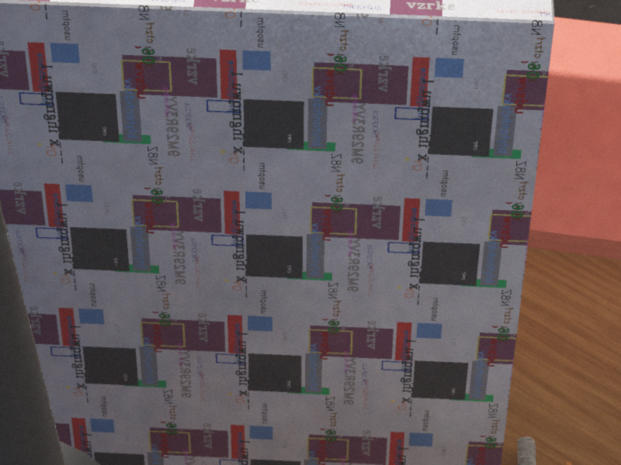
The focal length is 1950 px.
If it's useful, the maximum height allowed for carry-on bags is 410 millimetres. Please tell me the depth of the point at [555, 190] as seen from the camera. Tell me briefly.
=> It's roughly 955 millimetres from the lens.
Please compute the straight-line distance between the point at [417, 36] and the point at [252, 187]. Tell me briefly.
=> About 89 millimetres apart.
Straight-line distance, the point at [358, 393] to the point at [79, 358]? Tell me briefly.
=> Somewhere around 109 millimetres.
